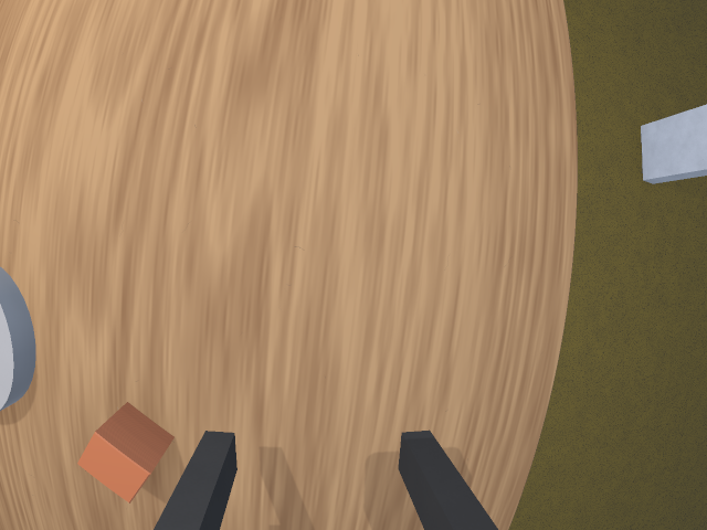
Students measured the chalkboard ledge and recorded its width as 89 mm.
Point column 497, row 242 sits 219 mm from the camera.
